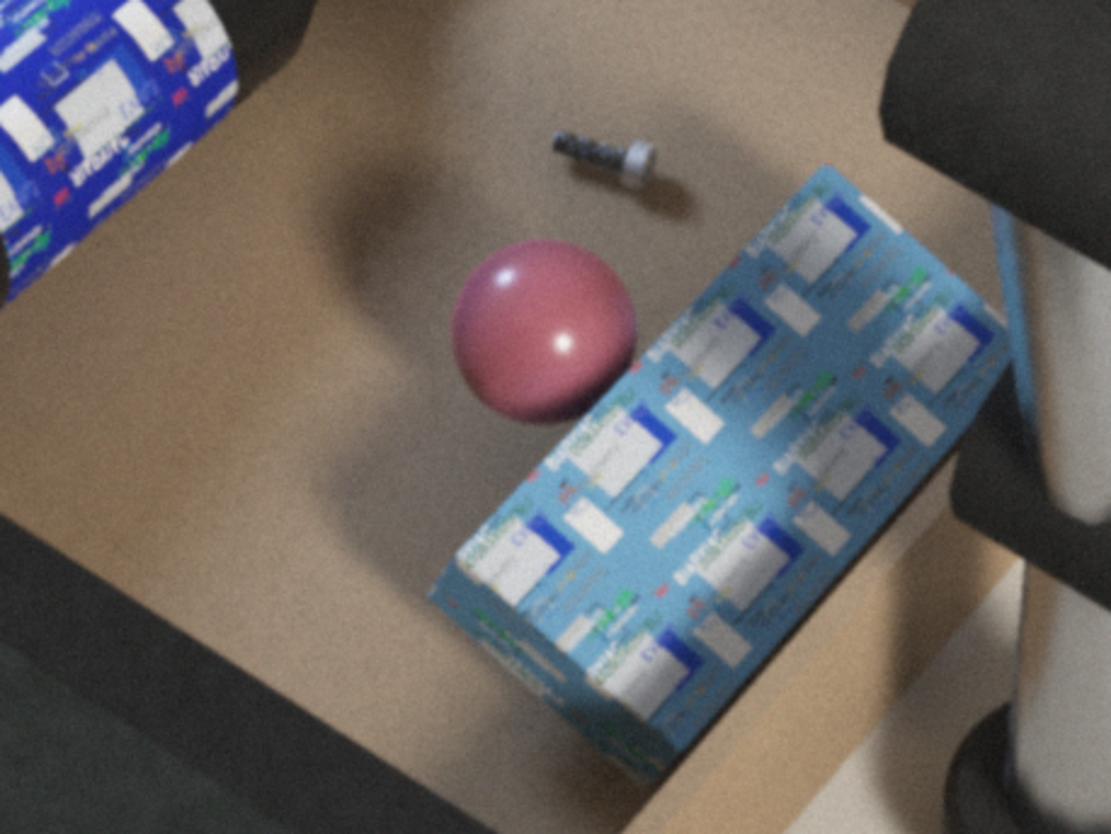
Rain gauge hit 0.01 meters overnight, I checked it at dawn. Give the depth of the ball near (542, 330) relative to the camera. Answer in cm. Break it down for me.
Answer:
Actual size ≈ 5.6 cm
Opposite edges: (476, 396), (608, 264)
Size in pixels = √((608 − 476)² + (396 − 264)²) = 187 px
Focal length ≈ 5240 px
Distance = focal length × actual size / size in pixels = 5240 × 5.6 / 187 = 156.9 cm
